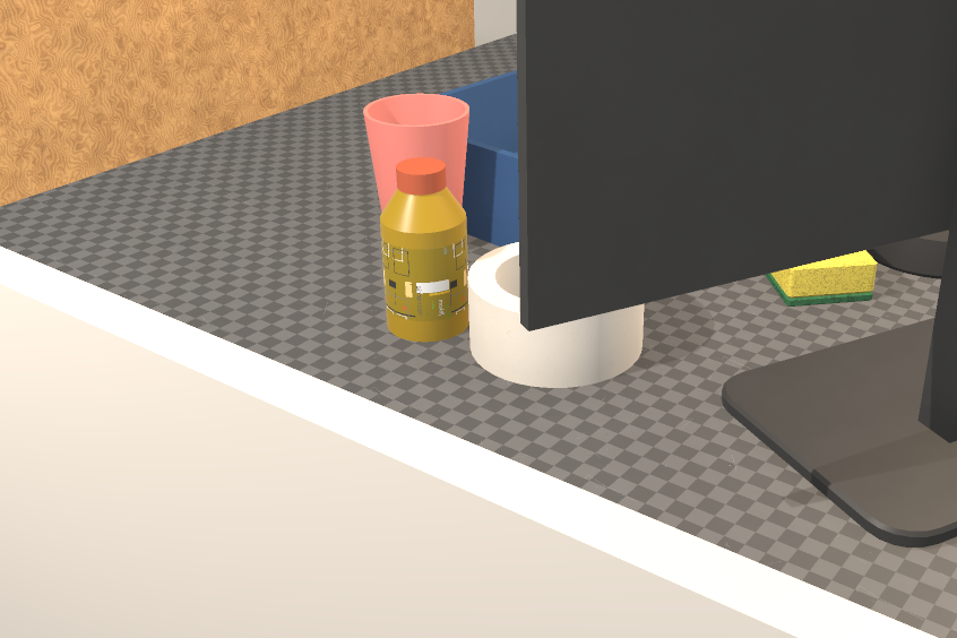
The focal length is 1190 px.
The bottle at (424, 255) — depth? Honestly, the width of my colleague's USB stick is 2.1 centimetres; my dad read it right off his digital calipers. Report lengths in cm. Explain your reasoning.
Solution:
Physical size ~ 5.1 cm
Opposite edges: (382, 251), (466, 247)
Size in the image = sqrt((466 - 382)**2 + (251 - 247)**2) = 84 px
Depth = focal length * physical size / size in the image = 1190 * 5.1 / 84 = 72.2 cm
